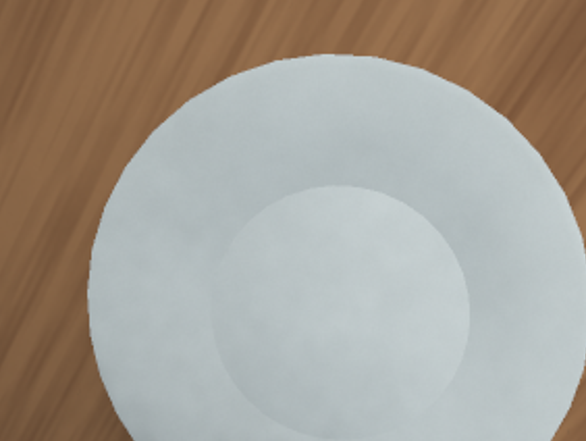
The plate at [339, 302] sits 17.4 cm from the camera.
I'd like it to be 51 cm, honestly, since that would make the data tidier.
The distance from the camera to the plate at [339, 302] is 17.4 cm.
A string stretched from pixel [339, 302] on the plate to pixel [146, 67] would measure 10.1 cm.
